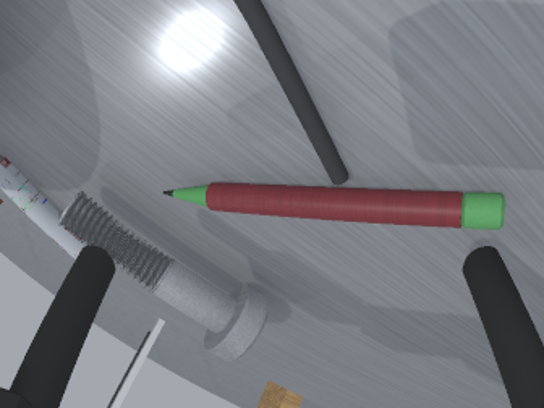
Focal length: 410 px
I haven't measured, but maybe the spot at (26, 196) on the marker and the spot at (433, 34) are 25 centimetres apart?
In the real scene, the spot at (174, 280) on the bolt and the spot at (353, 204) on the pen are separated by 9.8 centimetres, point to point.
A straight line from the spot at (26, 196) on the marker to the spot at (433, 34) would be 23 centimetres long.
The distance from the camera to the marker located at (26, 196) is 21.5 centimetres.
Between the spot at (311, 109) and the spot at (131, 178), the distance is 9.9 centimetres.
